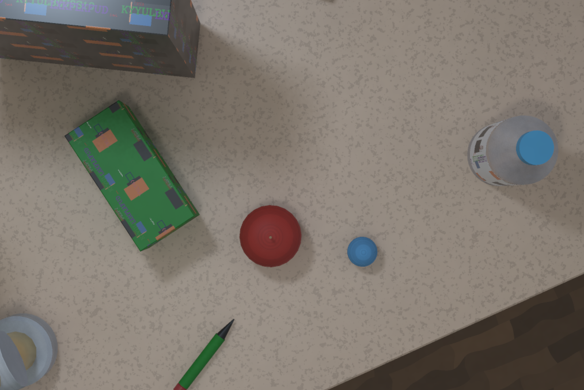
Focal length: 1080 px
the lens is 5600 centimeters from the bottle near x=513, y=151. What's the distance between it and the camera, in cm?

About 96.1 centimeters, going by the photo. Is 5600 centimeters a typo?

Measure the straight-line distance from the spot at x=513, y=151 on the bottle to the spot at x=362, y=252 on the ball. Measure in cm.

18.9 centimeters

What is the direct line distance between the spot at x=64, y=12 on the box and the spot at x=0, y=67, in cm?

31 centimeters

